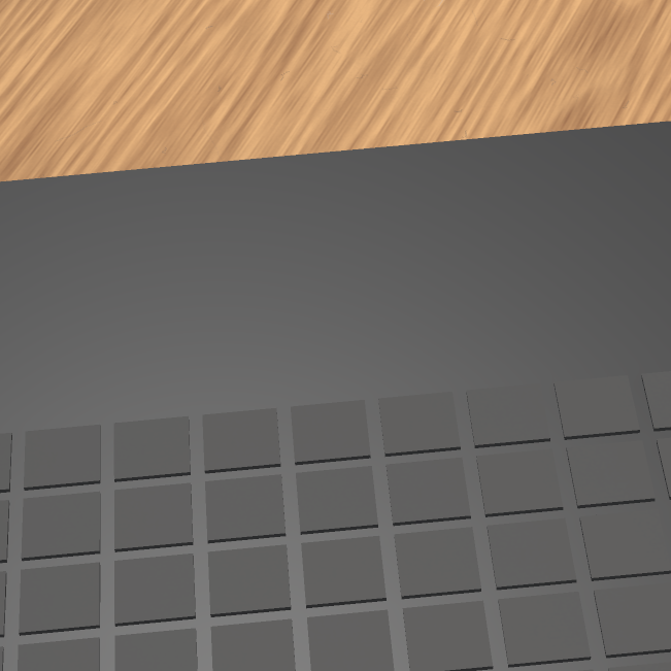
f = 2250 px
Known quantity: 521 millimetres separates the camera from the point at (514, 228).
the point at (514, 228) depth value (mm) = 521
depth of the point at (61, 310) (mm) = 511
